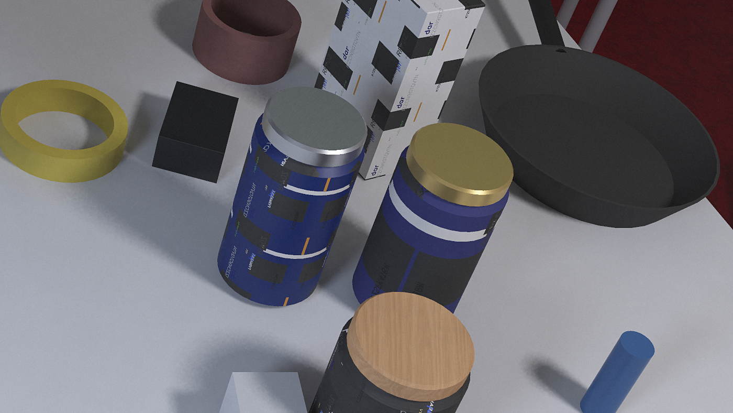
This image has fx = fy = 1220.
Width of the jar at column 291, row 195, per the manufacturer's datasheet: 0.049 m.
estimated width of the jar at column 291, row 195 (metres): 0.049
